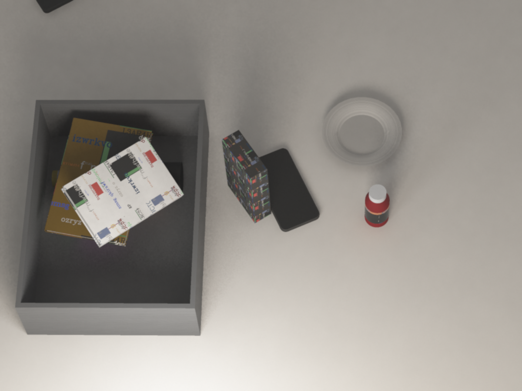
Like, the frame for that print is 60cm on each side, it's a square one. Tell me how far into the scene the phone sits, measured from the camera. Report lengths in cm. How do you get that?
Real size ≈ 6.8 cm
Edges: (270, 197), (303, 180)
Size in pixels = √((303 - 270)² + (197 - 180)²) = 37 px
Focal length ≈ 1630 px
Depth = focal length · real size / size in pixels = 1630 · 6.8 / 37 = 299.6 cm
